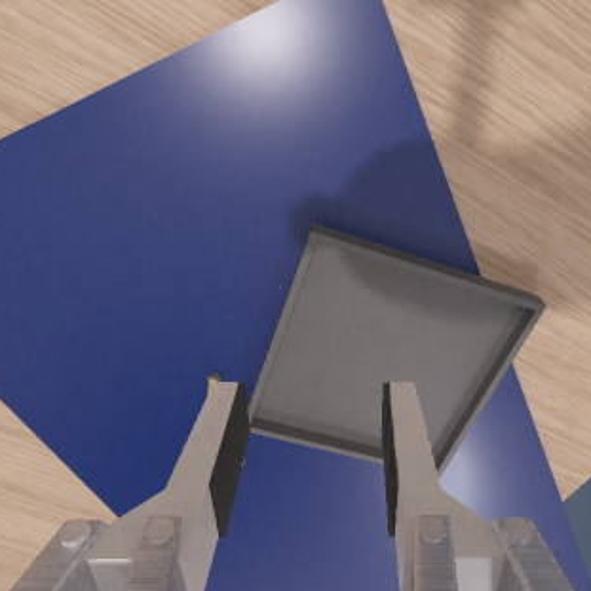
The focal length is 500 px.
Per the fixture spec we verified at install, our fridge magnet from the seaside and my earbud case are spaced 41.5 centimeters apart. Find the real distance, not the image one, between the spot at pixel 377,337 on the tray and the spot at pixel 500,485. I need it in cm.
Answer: 17.9 cm
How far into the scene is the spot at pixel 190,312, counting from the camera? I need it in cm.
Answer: 32.9 cm
